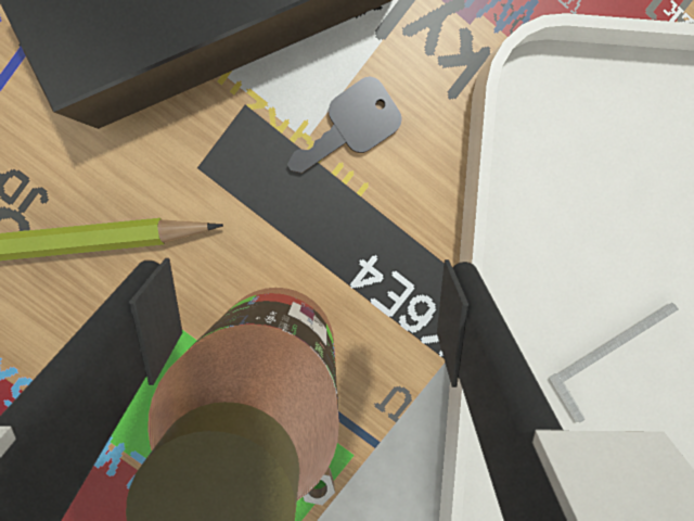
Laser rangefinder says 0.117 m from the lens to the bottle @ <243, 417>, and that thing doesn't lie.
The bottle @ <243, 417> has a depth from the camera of 0.117 m.
